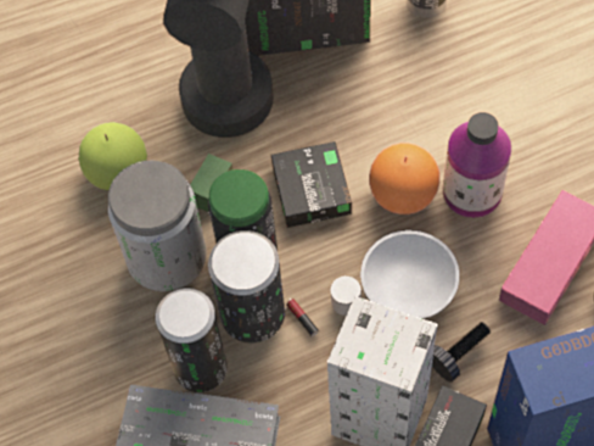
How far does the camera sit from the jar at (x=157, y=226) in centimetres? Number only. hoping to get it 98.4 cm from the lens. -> 117.4
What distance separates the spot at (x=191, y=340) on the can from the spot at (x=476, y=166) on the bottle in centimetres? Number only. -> 33.4
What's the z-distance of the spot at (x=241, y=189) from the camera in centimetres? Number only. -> 120
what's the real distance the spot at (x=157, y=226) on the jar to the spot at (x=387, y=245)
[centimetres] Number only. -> 24.8
